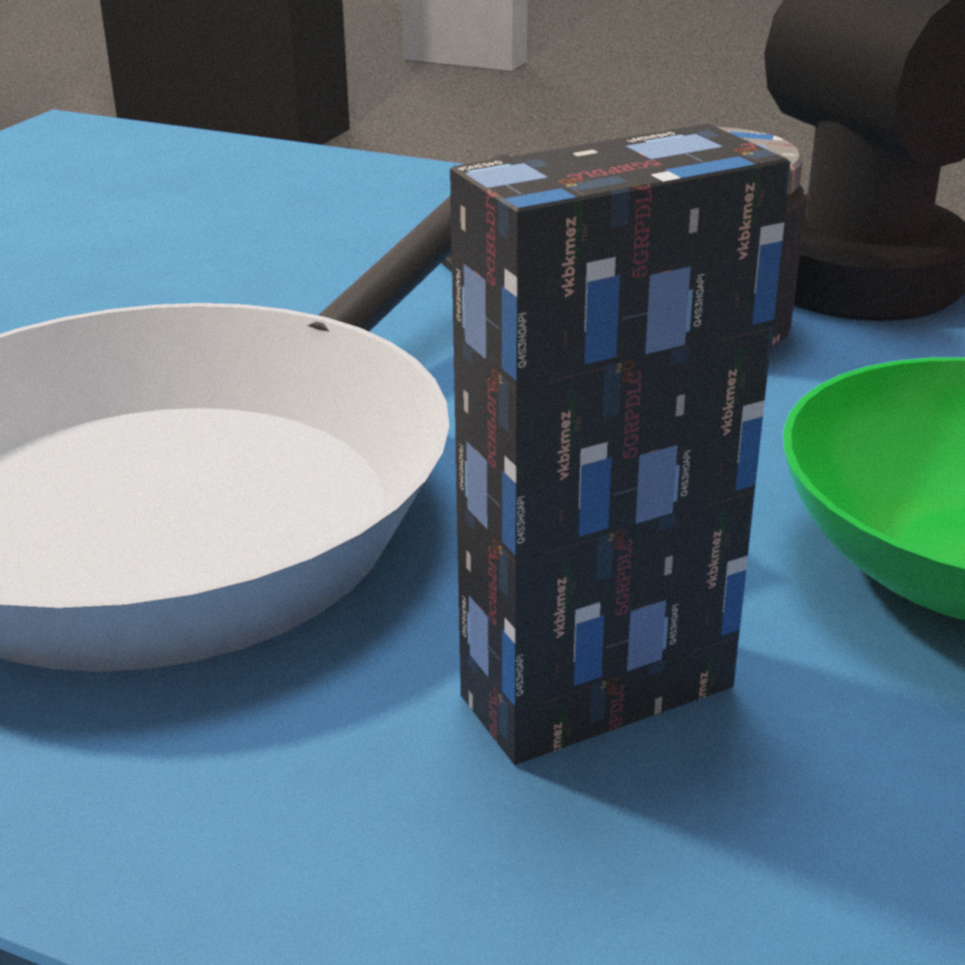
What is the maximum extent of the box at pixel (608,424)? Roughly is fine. Roughly 19 cm
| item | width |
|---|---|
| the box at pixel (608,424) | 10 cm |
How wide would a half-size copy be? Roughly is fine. 5 cm
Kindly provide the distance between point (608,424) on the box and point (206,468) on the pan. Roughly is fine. Roughly 28 cm
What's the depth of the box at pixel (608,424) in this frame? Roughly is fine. Roughly 42 cm
